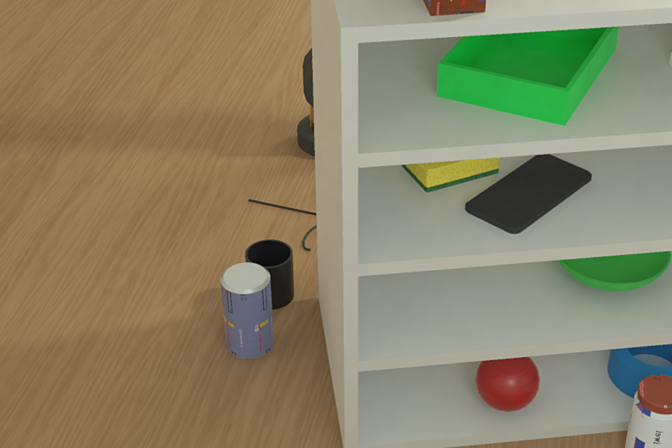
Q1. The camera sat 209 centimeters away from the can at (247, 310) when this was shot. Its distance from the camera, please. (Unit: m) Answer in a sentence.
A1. It's 2.09 m away.

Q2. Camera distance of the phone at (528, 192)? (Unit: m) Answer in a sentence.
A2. The depth is 1.85 m.

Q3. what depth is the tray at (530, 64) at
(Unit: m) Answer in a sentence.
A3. The camera is 1.81 m from the tray at (530, 64).

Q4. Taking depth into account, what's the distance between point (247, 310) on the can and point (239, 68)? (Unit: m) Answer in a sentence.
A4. It comes to 1.16 m.

